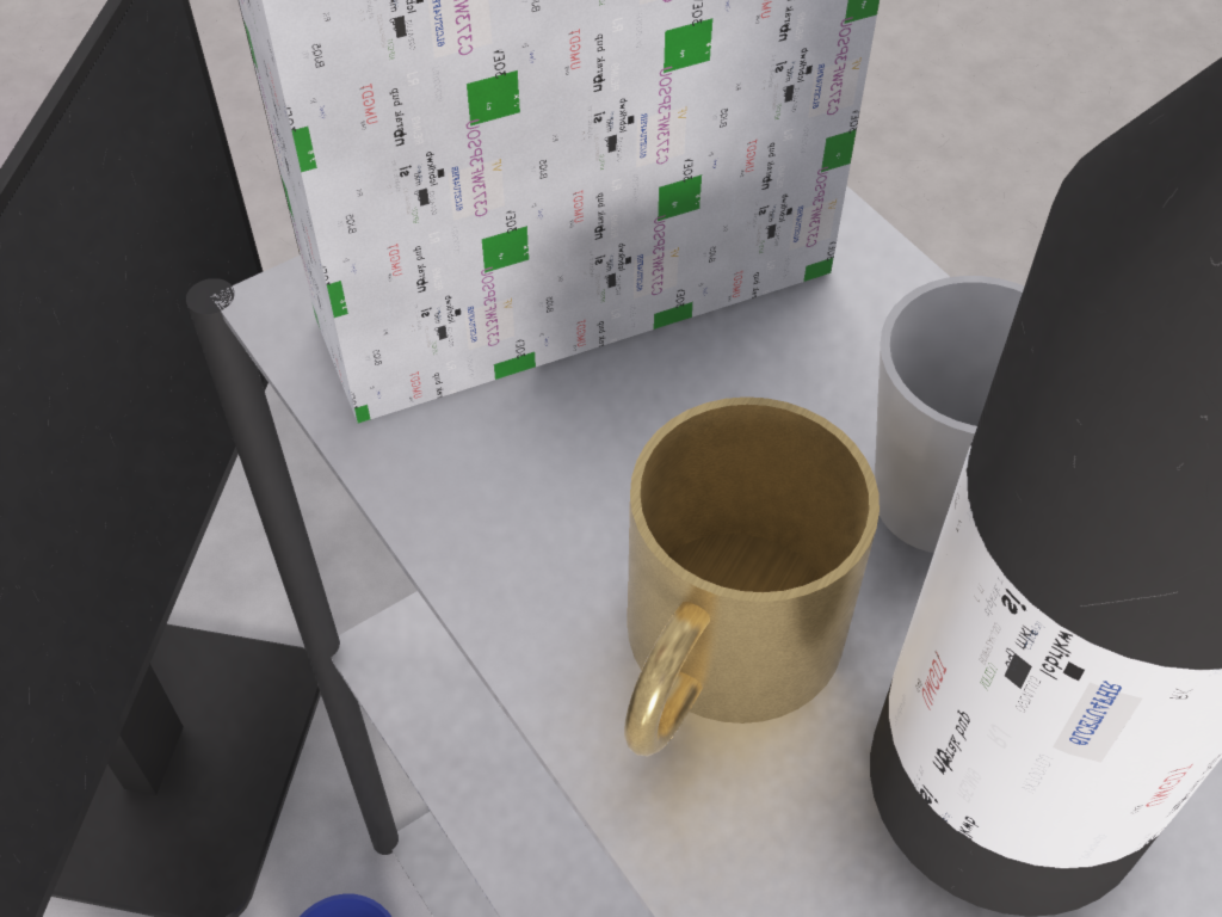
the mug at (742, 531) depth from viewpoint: 50.9 cm
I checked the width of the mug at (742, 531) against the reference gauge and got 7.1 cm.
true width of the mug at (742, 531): 7.1 cm
